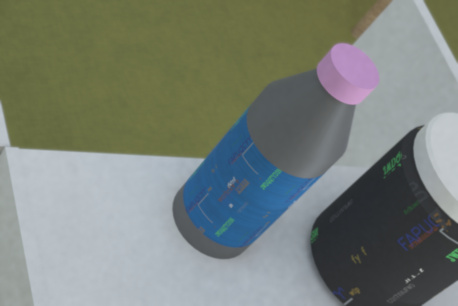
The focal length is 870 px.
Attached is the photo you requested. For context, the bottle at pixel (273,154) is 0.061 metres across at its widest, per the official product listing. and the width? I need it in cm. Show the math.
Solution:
Actual size = 6.1 cm (from the question)
Answer: 6.1 cm
